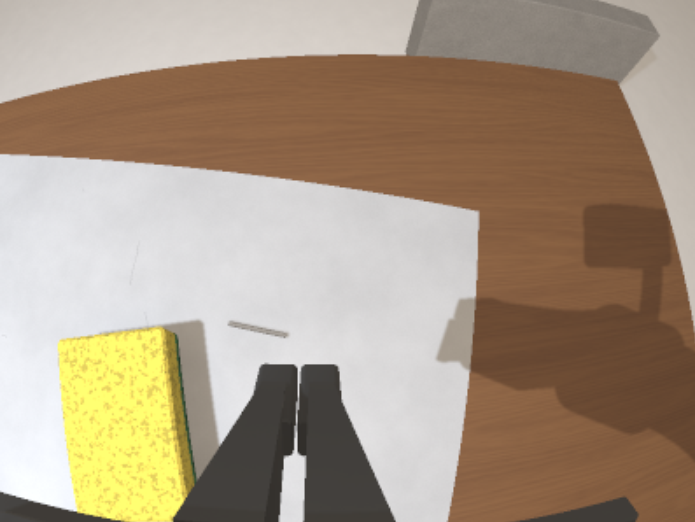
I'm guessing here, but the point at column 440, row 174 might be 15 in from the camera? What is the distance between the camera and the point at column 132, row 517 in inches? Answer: 7.6 in from the camera.
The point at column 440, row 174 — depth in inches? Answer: Looks like 12.1 in.
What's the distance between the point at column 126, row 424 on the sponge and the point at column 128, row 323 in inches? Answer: roughly 2.8 in
